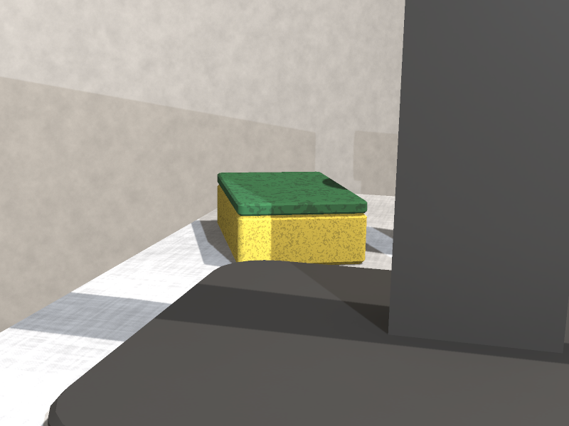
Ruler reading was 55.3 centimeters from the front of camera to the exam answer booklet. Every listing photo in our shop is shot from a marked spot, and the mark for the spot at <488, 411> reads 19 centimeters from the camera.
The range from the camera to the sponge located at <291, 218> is 35 centimeters.
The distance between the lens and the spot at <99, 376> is 20.6 centimeters.
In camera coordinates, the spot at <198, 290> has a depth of 28.5 centimeters.
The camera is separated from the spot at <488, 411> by 19 centimeters.
